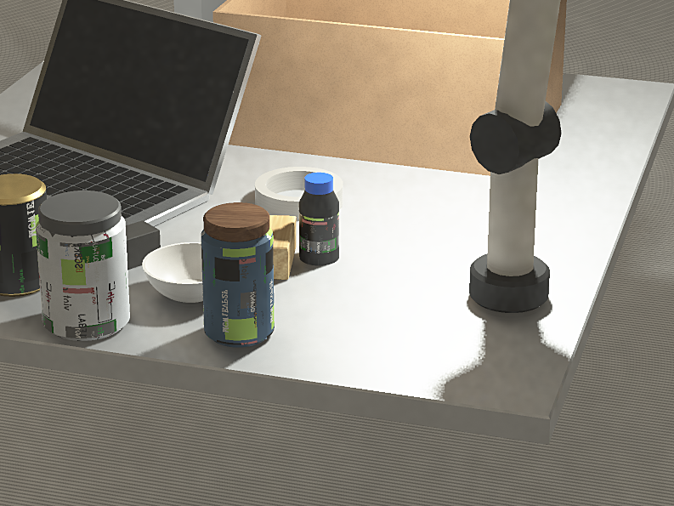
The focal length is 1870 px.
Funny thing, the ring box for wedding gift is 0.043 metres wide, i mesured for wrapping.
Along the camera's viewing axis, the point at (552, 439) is 2.88 metres out.
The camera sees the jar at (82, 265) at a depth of 1.8 metres.
